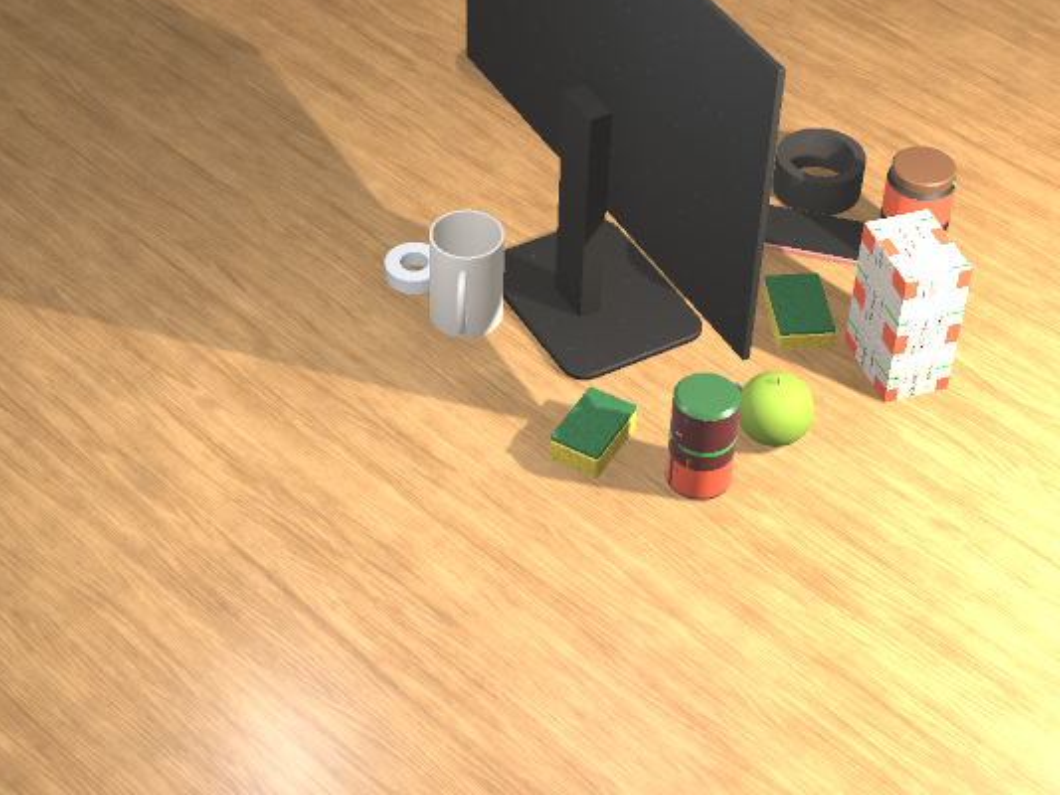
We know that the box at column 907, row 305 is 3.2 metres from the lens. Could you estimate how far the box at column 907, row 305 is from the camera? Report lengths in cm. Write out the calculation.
Depth = 320.0 cm (your figure)
There's nothing to calculate: the depth is 320.0 cm.
